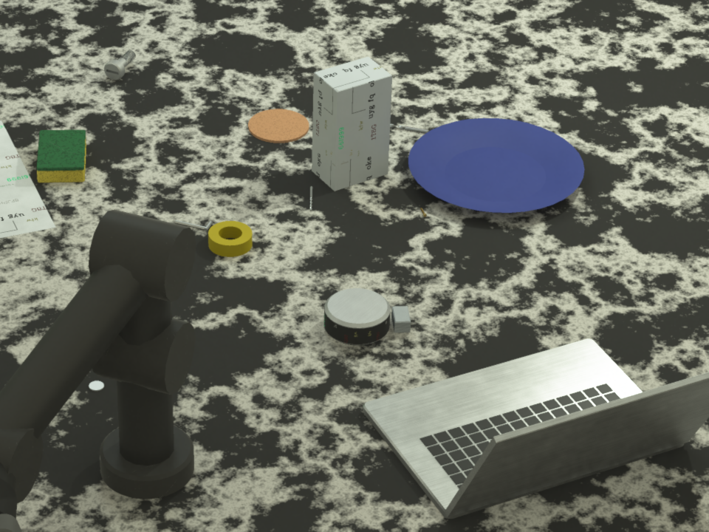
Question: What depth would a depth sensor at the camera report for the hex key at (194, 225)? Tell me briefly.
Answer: Somewhere near 3.01 m.

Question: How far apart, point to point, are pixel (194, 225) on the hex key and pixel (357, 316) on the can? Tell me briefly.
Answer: They're about 0.33 m apart.

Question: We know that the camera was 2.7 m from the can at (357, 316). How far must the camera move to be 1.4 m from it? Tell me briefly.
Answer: It works out to 1.3 m.

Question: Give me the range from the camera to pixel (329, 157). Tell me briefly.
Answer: The depth is 2.97 m.

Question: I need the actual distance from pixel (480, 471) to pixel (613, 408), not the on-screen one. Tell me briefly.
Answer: I get 0.16 m.

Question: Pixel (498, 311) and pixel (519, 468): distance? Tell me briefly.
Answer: I get 0.42 m.

